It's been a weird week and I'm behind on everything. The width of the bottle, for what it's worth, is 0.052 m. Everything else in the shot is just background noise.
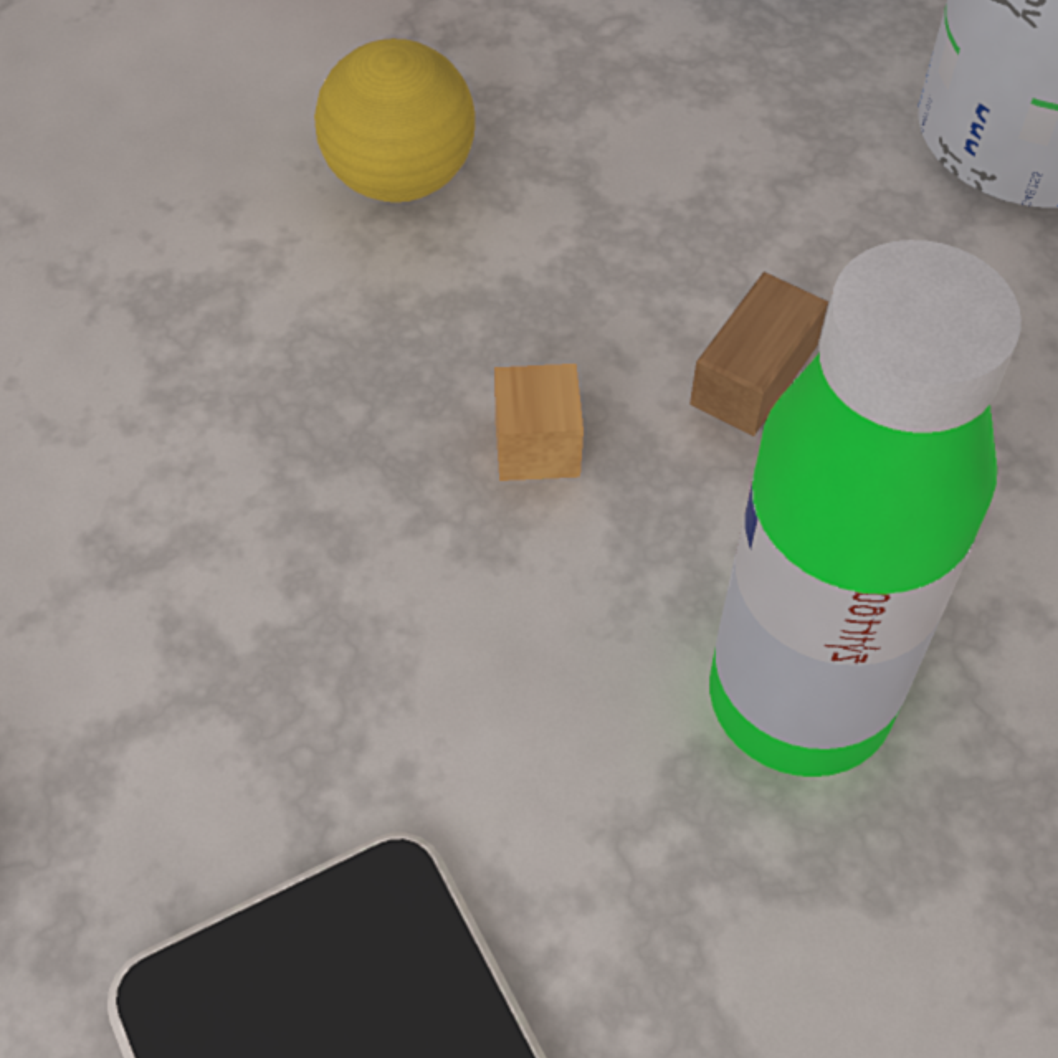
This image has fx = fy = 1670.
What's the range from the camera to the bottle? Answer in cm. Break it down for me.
Actual size = 5.2 cm, as given
Edge pixels: (755, 462), (967, 551)
Size in pixels = √((967 − 755)² + (551 − 462)²) = 230 px
Distance from the camera = focal length × actual size ÷ size in pixels = 1670 × 5.2 ÷ 230 = 37.8 cm
